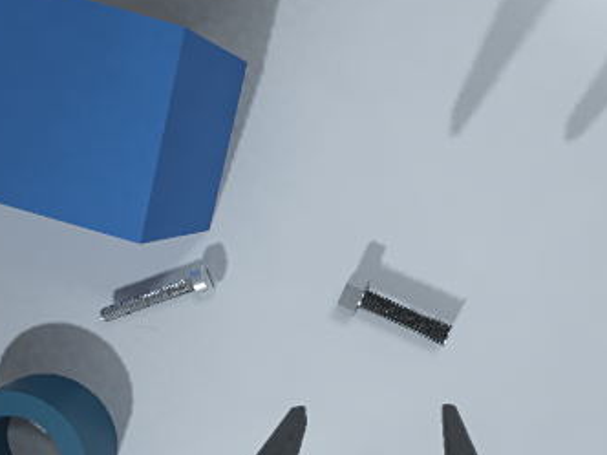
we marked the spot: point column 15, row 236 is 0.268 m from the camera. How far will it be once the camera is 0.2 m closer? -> 0.068 m
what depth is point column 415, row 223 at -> 0.231 m
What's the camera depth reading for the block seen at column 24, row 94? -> 0.203 m
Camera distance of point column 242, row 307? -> 0.249 m
